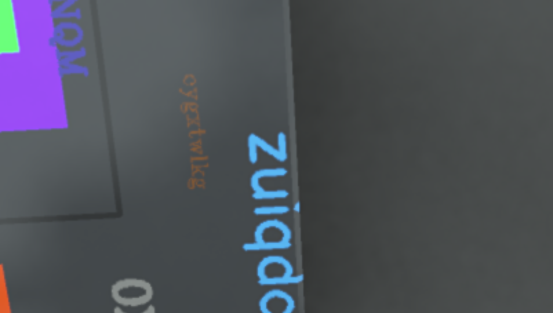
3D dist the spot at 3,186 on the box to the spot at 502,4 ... 9cm
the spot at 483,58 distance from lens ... 13cm
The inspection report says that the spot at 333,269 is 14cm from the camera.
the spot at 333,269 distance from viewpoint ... 14cm
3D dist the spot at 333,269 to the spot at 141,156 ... 5cm
